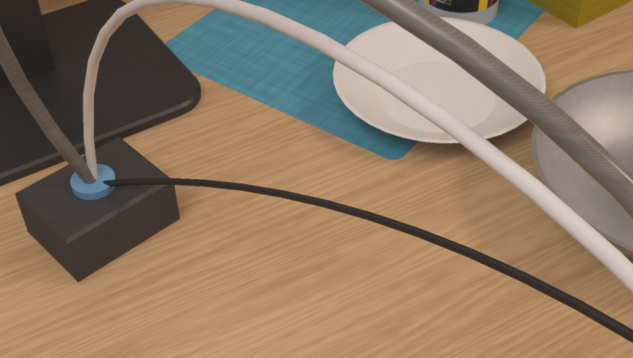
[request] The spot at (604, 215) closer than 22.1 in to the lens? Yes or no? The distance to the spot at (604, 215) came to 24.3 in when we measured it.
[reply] no
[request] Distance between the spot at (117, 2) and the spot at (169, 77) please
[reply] Straight line: 5.2 in.
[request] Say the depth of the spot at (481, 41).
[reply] 29.5 in from the camera.
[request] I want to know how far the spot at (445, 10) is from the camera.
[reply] It's 31 in away.
